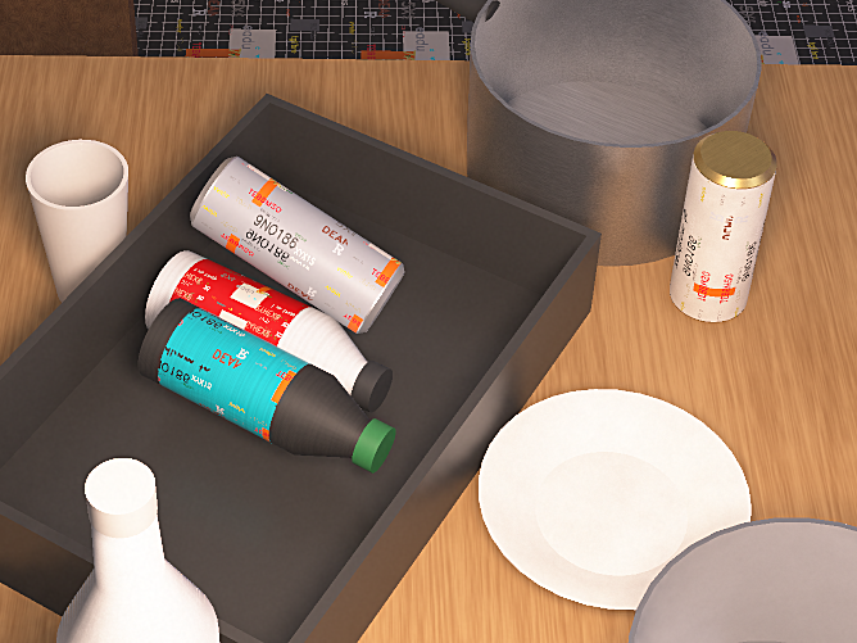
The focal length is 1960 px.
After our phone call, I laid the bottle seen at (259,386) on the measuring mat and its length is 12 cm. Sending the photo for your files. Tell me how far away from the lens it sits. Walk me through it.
Real size = 12.0 cm (from the question)
Opposite edges: (148, 330), (388, 452)
Size in pixels = sqrt((388 - 148)^2 + (452 - 330)^2) = 269 px
Depth = focal length * real size / size in pixels = 1960 * 12.0 / 269 = 87.4 cm
